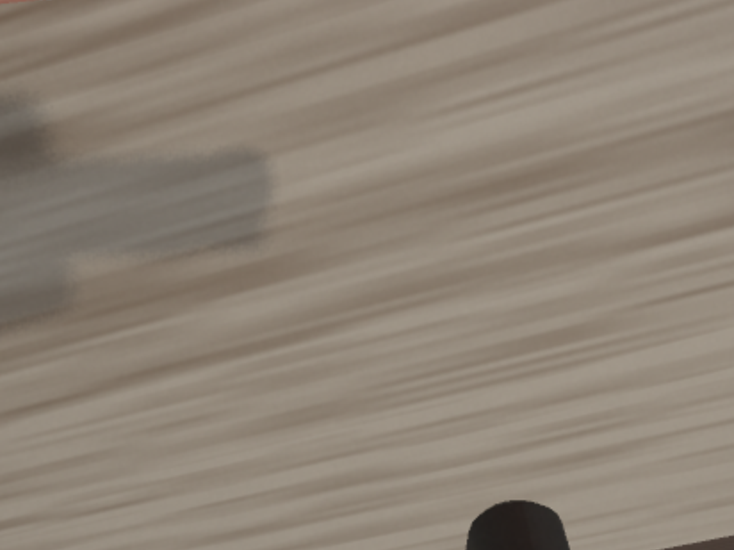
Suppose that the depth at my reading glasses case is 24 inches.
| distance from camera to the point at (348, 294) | 9.5 inches. |
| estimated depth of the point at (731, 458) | 11.2 inches. |
